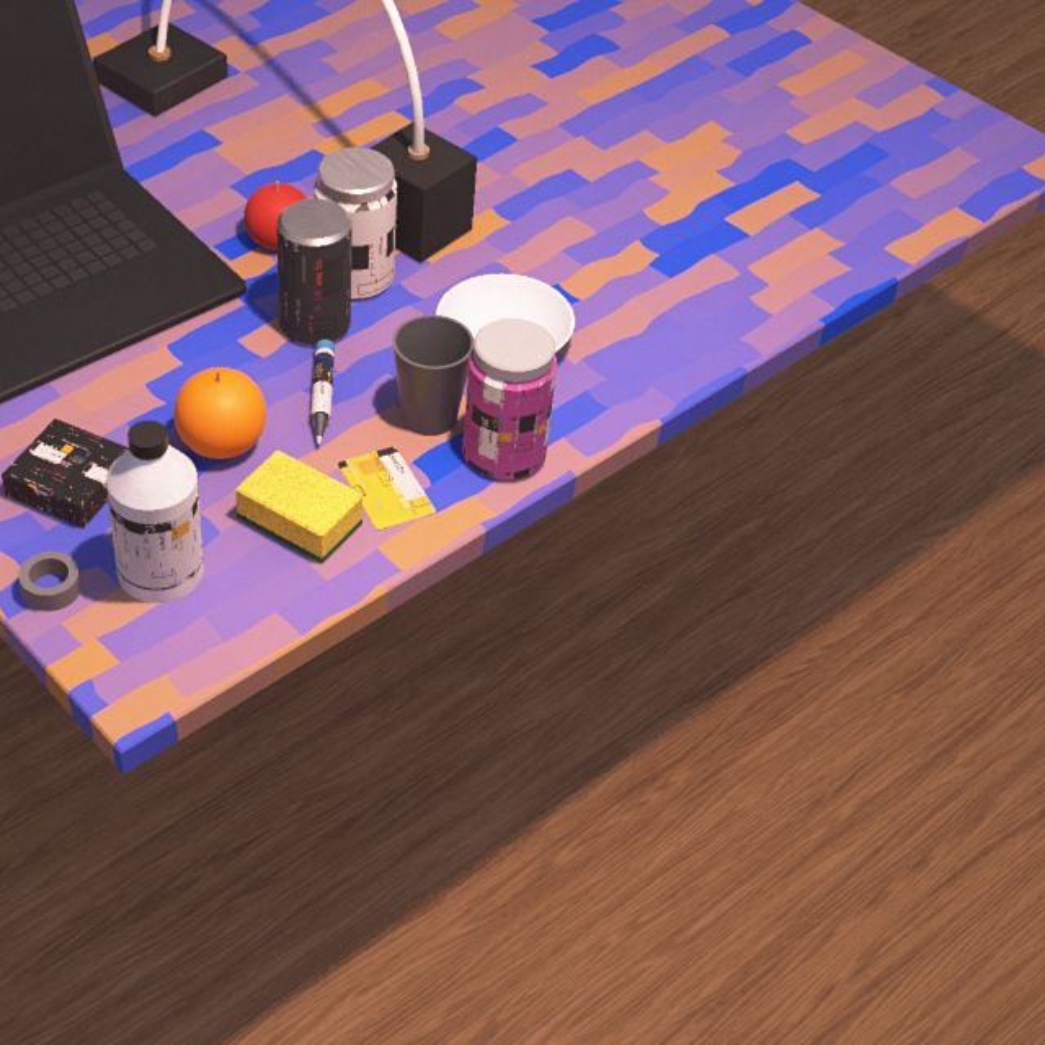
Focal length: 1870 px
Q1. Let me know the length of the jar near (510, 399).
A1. around 0.14m

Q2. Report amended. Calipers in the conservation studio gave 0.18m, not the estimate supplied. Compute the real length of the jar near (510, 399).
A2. 0.18m

